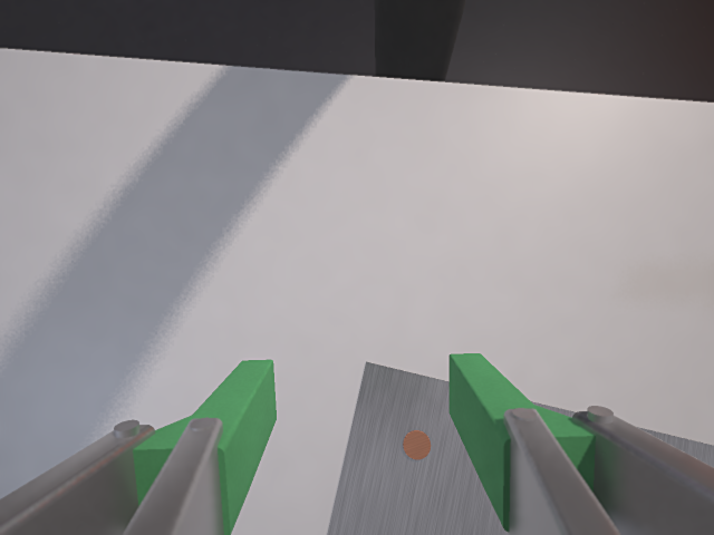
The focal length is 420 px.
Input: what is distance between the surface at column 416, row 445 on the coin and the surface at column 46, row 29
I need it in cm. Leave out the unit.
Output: 146.9
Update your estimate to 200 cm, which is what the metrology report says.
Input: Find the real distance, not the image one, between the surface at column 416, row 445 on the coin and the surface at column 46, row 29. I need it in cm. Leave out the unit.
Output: 200
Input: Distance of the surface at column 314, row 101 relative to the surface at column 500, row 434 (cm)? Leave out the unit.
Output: 41.5
